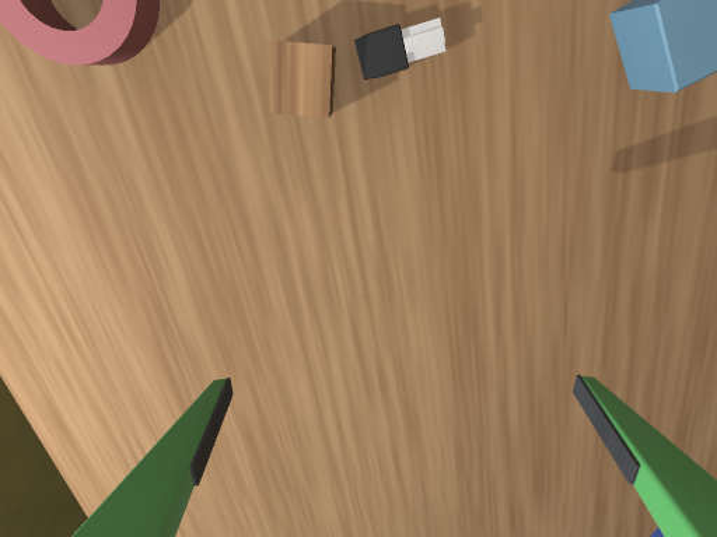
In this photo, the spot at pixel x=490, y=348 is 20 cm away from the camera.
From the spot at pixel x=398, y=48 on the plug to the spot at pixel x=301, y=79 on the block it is 3.2 cm.
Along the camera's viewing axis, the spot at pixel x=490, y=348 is 20 cm out.
